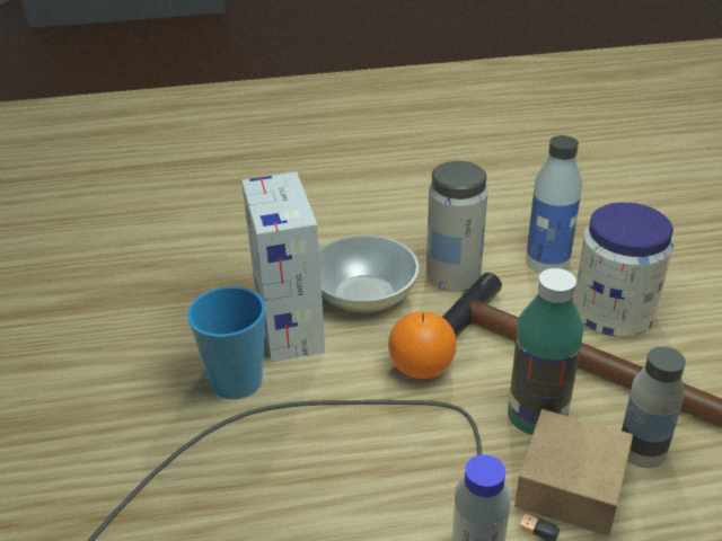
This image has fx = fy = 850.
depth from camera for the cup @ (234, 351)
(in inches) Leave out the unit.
30.5
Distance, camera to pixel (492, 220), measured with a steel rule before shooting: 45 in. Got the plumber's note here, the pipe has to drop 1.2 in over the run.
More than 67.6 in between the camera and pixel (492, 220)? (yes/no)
no
